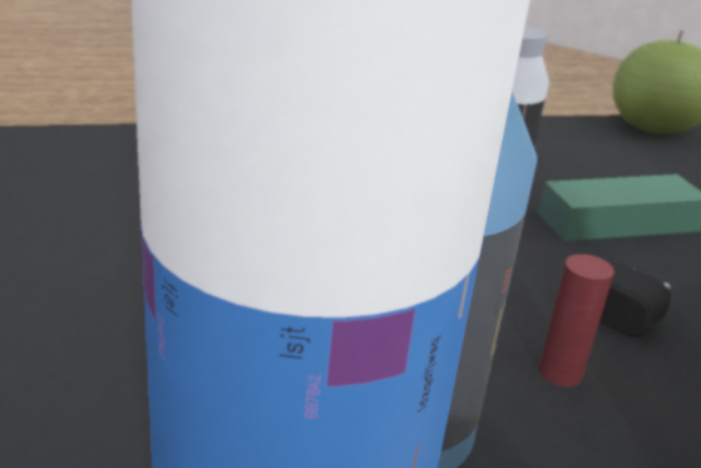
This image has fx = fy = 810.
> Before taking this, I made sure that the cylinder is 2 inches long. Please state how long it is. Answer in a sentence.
I'll go with the given 2 inches.
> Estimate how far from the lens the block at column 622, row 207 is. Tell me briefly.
Depth: 15.5 inches.
